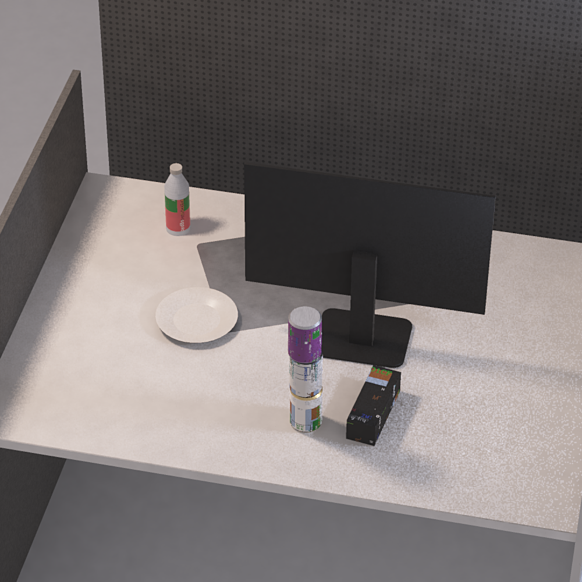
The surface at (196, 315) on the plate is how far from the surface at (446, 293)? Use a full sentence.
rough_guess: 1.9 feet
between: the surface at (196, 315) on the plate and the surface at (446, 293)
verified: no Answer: A straight line from the surface at (196, 315) on the plate to the surface at (446, 293) would be 2.1 feet long.
